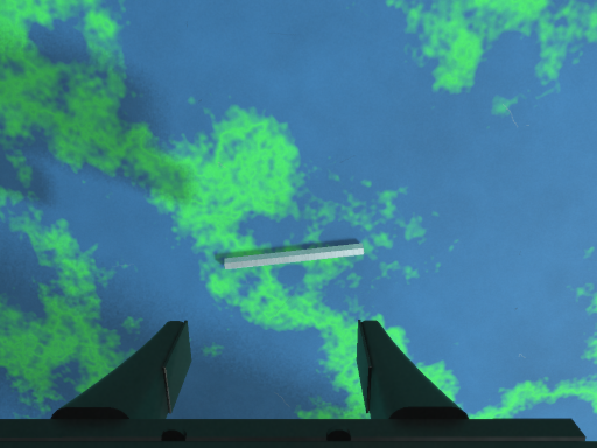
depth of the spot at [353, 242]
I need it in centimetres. 19.9cm
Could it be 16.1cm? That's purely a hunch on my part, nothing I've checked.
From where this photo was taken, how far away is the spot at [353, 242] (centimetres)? 19.9cm
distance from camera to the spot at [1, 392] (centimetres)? 23cm
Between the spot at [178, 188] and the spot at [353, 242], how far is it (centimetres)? 8.3cm
